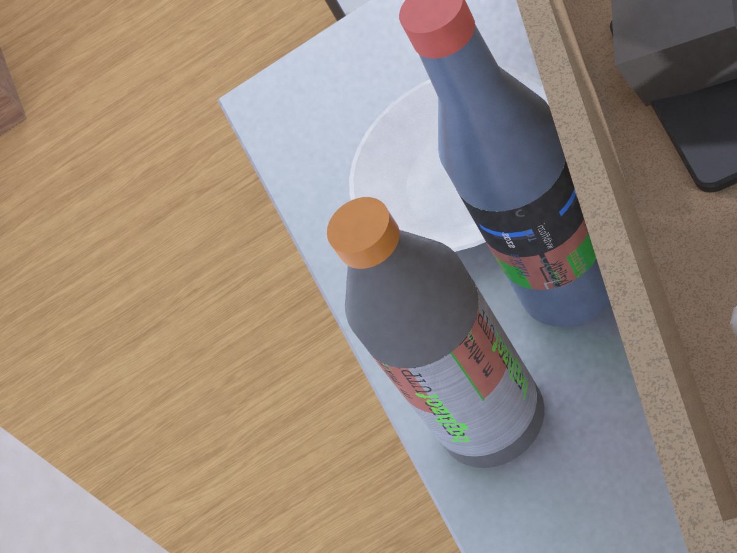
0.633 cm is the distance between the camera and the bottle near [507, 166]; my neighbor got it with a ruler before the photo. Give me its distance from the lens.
Roughly 0.633 meters. The 0.633 cm figure must have the wrong number or unit.
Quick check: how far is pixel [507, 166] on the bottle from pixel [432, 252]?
That's roughly 0.06 meters.
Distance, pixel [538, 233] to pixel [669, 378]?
Roughly 0.226 meters.
